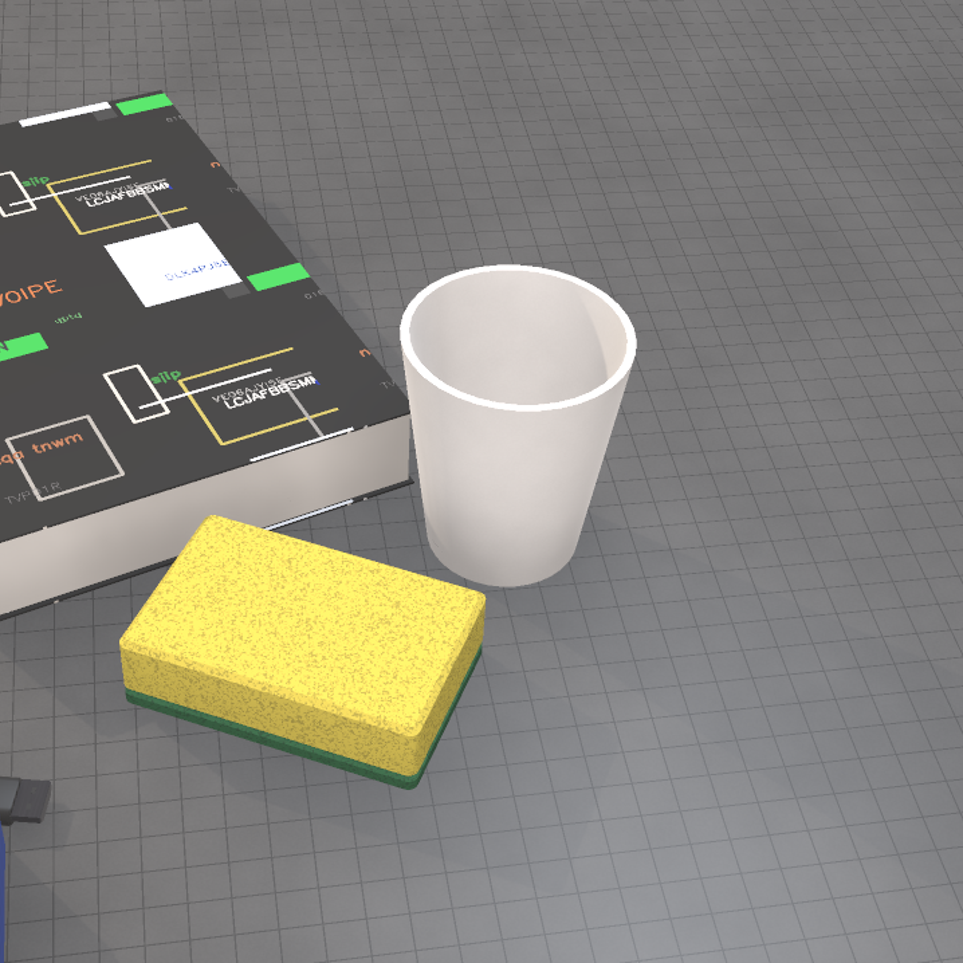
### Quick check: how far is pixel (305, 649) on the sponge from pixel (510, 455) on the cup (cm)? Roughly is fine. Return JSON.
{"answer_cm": 9}

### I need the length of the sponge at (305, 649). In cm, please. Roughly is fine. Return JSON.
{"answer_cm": 10}

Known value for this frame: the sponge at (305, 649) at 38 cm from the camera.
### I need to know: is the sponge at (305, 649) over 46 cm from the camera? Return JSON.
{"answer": false}

